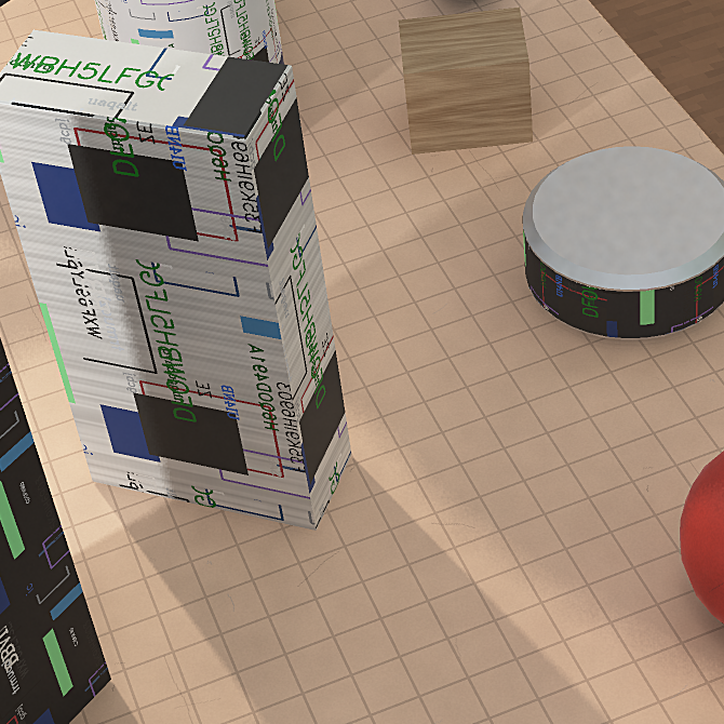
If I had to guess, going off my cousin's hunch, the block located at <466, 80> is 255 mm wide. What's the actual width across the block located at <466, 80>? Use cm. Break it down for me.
Distance from the camera: about 81.2 cm
Edge pixels: (405, 87), (528, 74)
Size in pixels = sqrt((528 - 405)^2 + (87 - 74)^2) = 124 px
Focal length: about 1890 px
True size = distance from the camera * size in pixels / focal length = 81.2 * 124 / 1890 = 5.3 cm
